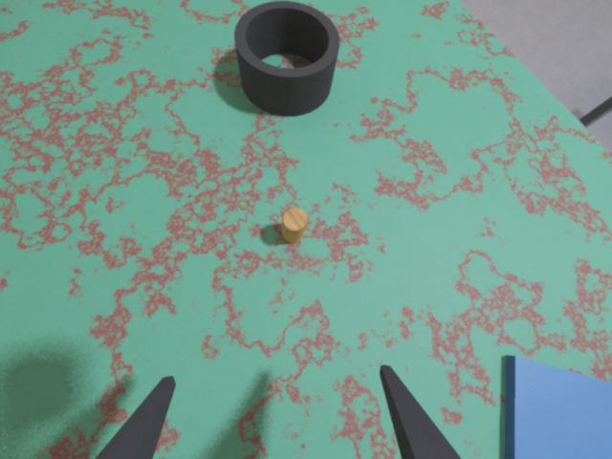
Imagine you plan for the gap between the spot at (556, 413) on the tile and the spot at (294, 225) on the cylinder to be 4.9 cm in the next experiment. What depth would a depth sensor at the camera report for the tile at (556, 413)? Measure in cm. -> 20.9 cm
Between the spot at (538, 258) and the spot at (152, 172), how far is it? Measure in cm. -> 35.6 cm
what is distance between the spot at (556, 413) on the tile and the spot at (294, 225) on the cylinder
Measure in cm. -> 23.5 cm
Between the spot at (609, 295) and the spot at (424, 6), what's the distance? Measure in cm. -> 37.7 cm
